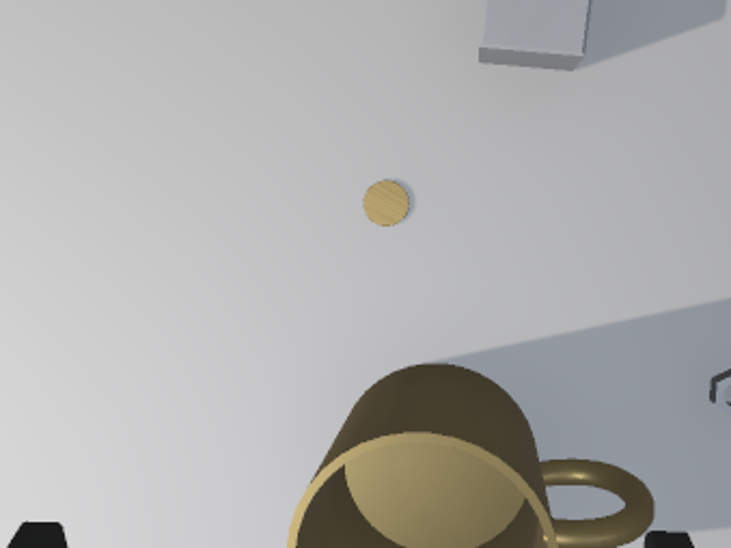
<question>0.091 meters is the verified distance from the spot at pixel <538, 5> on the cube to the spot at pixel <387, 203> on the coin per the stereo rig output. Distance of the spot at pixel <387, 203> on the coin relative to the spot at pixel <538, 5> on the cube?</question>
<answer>0.091 meters</answer>
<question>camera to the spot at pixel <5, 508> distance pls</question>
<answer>0.335 meters</answer>
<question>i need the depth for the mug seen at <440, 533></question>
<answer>0.305 meters</answer>
